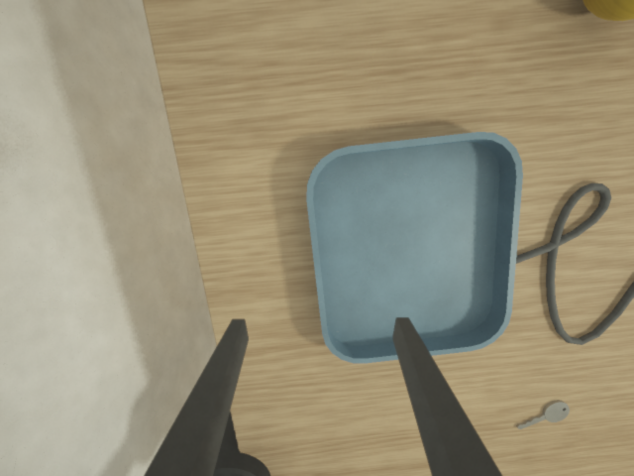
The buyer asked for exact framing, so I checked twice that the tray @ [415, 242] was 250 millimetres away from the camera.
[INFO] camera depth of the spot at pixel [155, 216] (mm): 473
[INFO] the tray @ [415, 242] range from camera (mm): 250
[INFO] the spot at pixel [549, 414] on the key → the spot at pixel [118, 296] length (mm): 554
